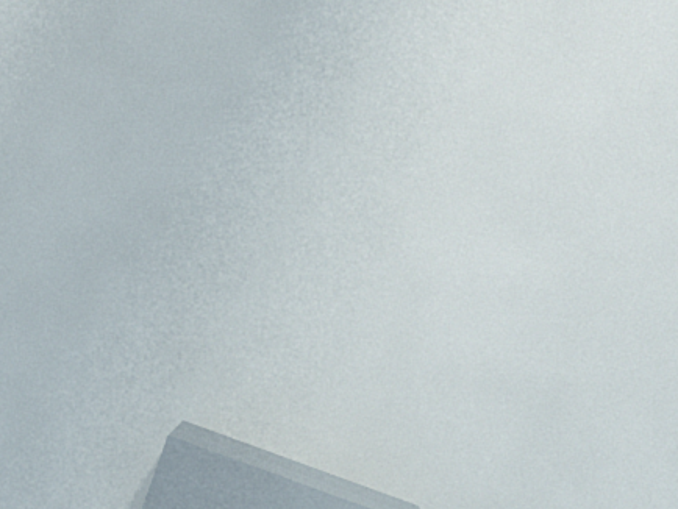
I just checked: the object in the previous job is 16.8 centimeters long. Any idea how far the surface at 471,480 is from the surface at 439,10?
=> ~16.9 centimeters
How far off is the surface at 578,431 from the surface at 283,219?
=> ~13.1 centimeters
